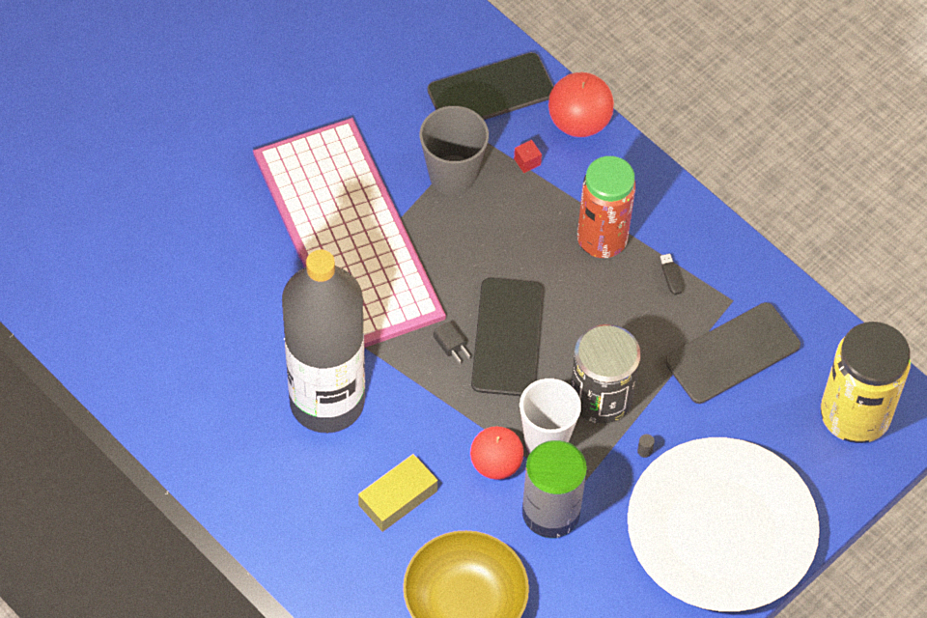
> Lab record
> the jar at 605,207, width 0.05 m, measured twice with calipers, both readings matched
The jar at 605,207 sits 2.55 m from the camera.
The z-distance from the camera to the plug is 2.57 m.
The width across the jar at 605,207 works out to 0.05 m.
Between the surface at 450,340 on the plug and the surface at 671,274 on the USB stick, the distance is 0.24 m.
